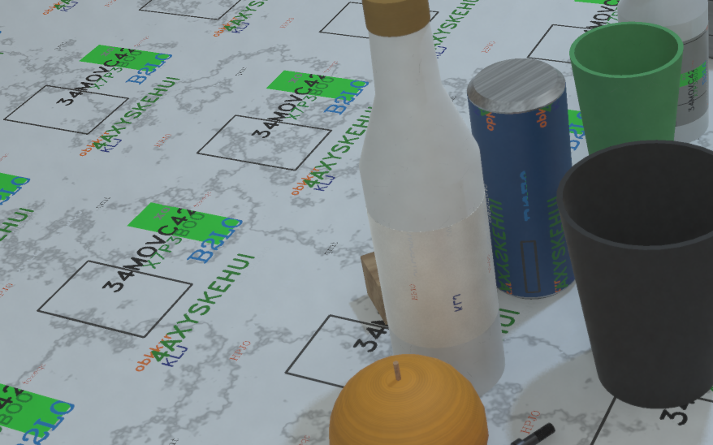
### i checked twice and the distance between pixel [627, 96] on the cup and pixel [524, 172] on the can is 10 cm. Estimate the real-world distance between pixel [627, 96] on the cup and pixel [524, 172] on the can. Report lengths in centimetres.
10 cm.

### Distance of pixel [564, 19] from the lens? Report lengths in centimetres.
Around 101.8 cm.

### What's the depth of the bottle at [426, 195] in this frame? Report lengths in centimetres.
Around 62.8 cm.

